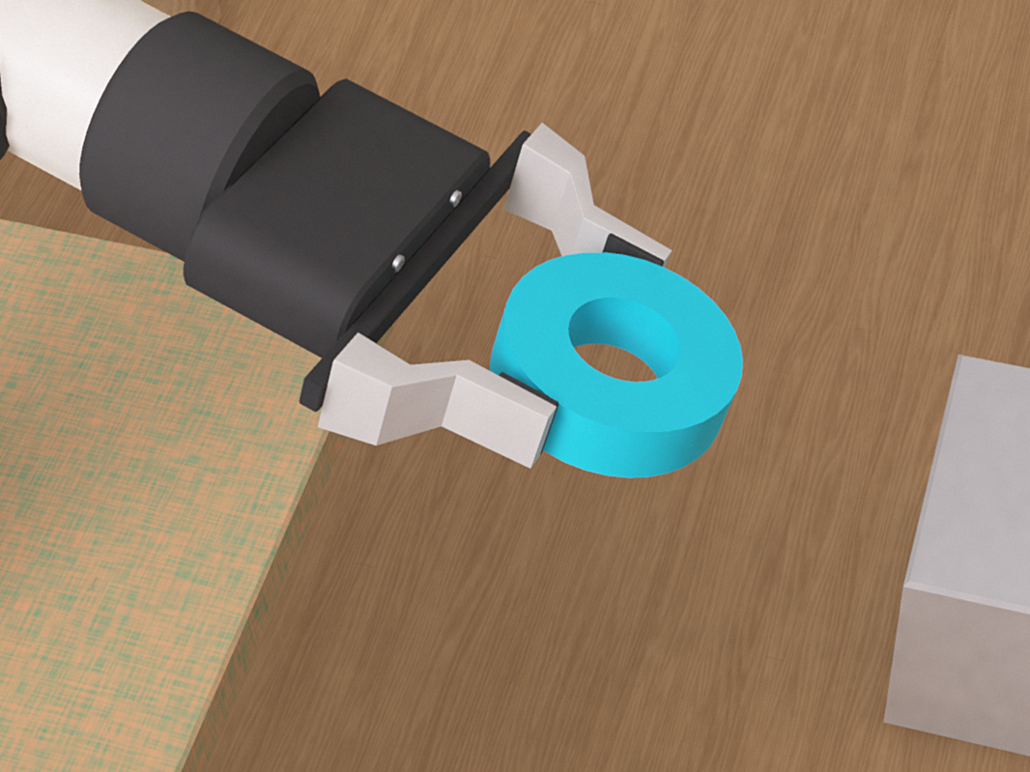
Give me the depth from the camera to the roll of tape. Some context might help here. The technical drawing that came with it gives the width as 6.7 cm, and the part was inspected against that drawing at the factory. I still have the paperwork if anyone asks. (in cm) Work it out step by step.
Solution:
True size ≈ 6.7 cm (given)
Edges: (500, 322), (729, 408)
Size in the image = sqrt((729 - 500)^2 + (408 - 322)^2) = 245 px
Focal length ≈ 2270 px
Depth = focal length * true size / size in the image = 2270 * 6.7 / 245 = 62.1 cm
